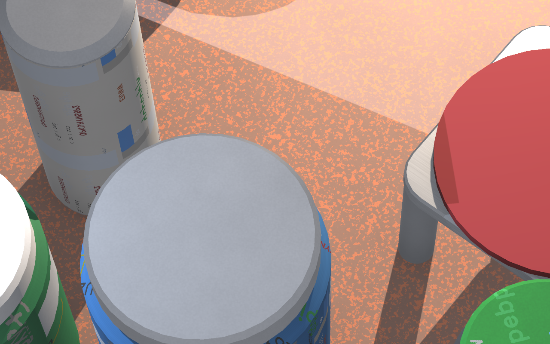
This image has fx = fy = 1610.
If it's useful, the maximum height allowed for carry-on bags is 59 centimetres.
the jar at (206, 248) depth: 54.2 centimetres.
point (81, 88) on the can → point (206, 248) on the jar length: 11 centimetres.
